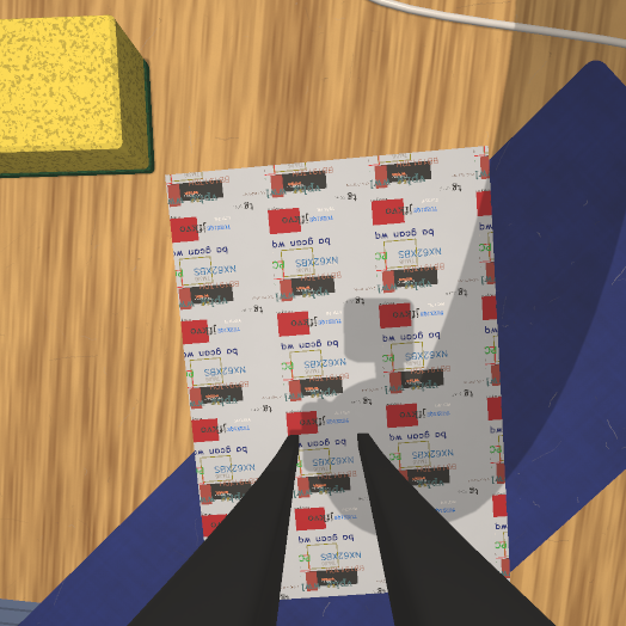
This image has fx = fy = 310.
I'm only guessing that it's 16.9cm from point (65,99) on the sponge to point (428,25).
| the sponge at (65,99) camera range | 17cm. |
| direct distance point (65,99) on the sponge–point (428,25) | 21.9cm. |
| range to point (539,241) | 19.9cm. |
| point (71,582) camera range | 21.7cm. |
